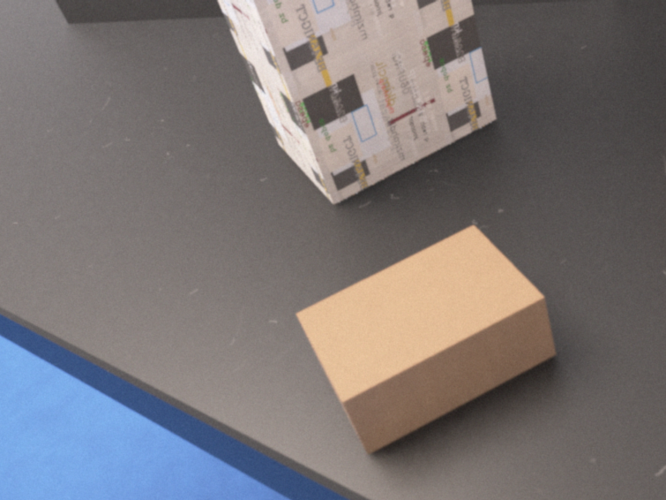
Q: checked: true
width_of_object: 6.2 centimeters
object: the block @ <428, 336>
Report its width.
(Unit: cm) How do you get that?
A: True span ≈ 6.2 cm (as stated)
So the width is 6.2 cm.
